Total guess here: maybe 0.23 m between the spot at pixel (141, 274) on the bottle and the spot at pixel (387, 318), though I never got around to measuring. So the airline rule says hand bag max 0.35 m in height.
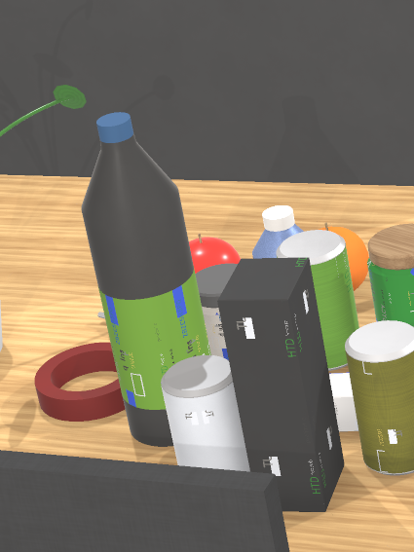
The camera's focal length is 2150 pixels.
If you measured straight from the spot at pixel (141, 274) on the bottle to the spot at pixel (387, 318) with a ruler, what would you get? I get 0.25 m.
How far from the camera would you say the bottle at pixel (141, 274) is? The camera is 1.89 m from the bottle at pixel (141, 274).
